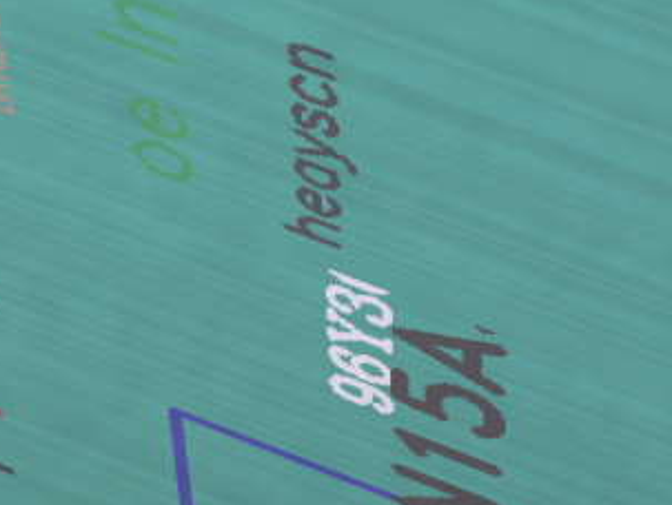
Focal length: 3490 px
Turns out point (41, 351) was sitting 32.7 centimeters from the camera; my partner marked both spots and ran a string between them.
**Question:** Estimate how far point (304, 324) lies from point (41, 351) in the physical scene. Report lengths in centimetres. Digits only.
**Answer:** 3.7

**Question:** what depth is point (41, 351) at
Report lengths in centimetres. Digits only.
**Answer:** 32.7

